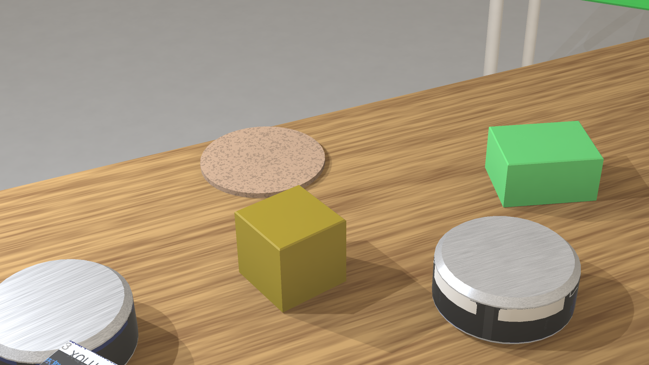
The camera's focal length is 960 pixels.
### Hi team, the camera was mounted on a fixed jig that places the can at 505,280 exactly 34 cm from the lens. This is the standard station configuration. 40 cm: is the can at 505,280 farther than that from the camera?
No.

